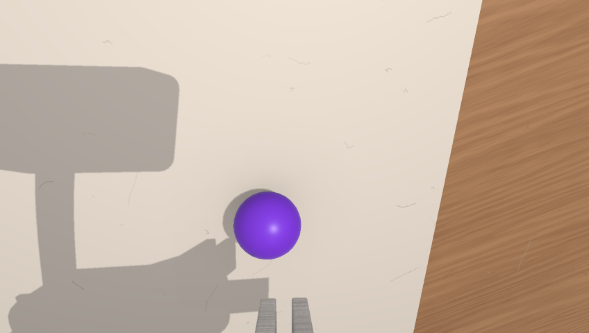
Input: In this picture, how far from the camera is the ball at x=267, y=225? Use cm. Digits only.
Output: 17.3
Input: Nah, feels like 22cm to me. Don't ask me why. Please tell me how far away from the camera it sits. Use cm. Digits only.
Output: 17.3
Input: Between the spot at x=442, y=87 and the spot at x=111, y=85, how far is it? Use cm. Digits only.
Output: 15.3
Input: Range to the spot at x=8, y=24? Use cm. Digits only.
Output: 14.7
